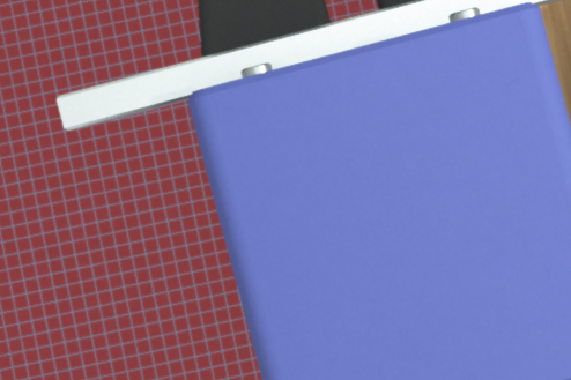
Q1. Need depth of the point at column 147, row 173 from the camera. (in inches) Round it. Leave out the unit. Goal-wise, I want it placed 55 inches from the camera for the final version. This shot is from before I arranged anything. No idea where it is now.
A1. 57

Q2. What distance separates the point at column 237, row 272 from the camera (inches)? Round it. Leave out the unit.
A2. 11

